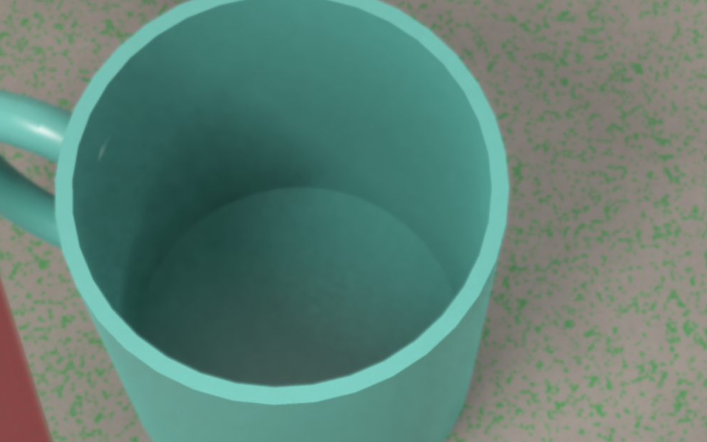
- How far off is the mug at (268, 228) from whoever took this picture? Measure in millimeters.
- 412 millimetres
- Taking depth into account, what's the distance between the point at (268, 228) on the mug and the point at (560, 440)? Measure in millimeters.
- 82 millimetres
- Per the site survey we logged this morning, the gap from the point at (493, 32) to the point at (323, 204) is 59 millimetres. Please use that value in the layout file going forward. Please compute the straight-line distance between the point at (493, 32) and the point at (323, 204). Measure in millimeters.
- 59 millimetres
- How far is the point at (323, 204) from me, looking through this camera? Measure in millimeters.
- 399 millimetres
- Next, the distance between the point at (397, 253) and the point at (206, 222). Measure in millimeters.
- 43 millimetres
